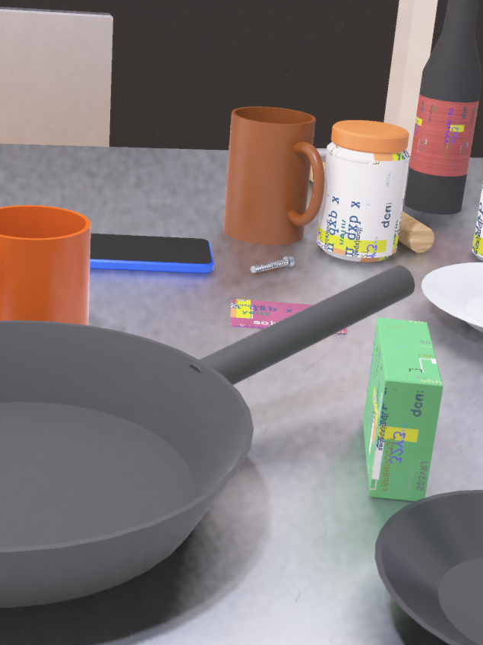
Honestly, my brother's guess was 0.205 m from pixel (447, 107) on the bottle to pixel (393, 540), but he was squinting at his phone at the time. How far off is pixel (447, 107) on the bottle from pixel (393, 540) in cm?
65.4 cm.
